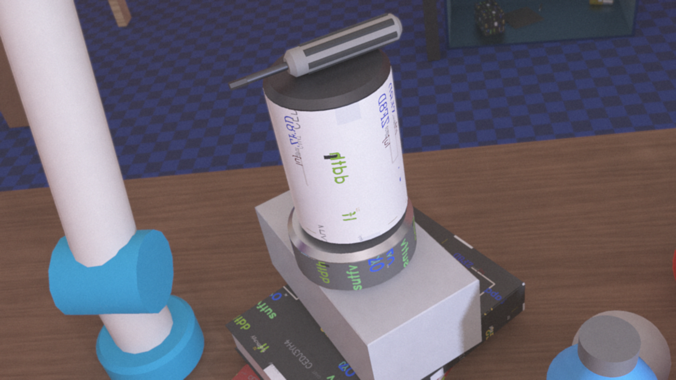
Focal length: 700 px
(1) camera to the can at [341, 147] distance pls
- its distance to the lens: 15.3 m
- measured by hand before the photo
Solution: About 15.3 inches, going by the photo. Is 15.3 m a typo?
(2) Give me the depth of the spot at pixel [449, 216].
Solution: 25.7 inches
